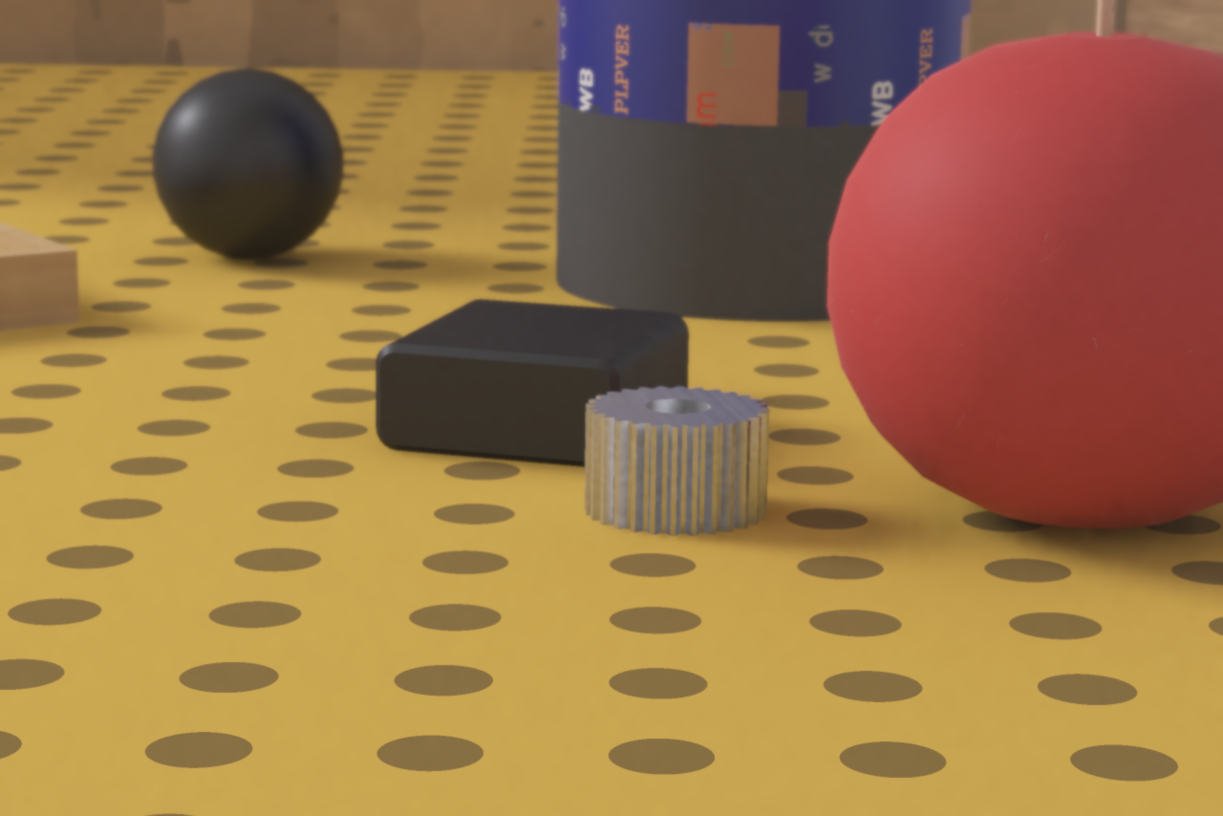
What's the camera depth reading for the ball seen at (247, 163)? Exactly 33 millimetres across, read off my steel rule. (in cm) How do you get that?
Real size: about 3.3 cm (your figure)
Edges: (152, 163), (343, 163)
Size in pixels = 343 - 152 = 191 px
Focal length: about 2900 px
Depth = focal length * real size / size in pixels = 2900 * 3.3 / 191 = 50.1 cm
